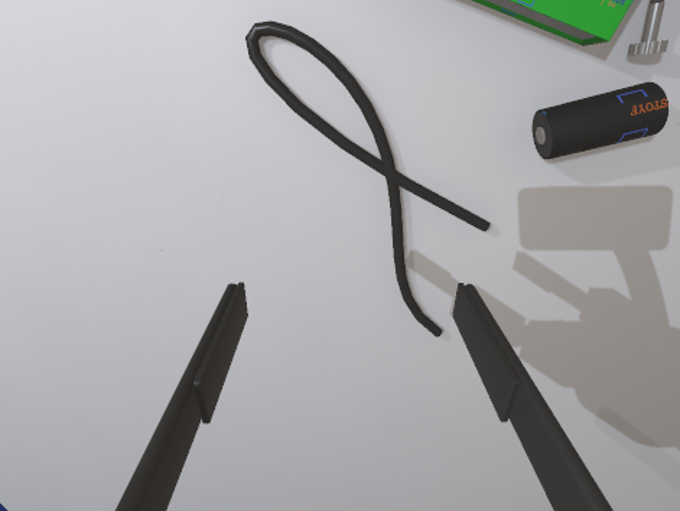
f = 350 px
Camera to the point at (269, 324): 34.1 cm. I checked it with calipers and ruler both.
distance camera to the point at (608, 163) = 24.5 cm
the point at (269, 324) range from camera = 34.1 cm
